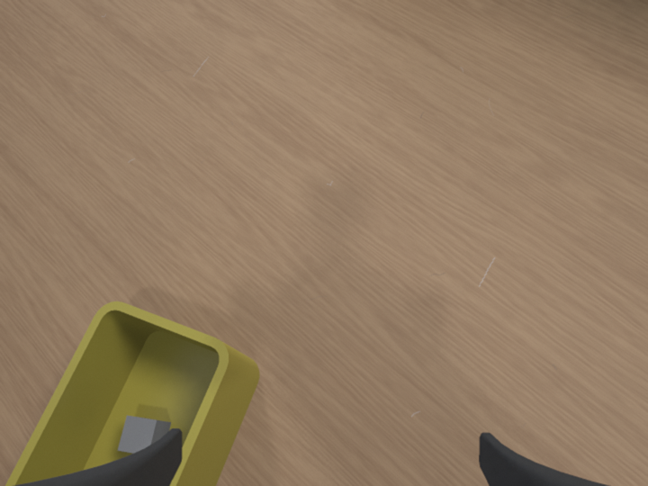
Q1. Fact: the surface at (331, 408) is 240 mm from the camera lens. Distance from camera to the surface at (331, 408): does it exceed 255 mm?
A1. no

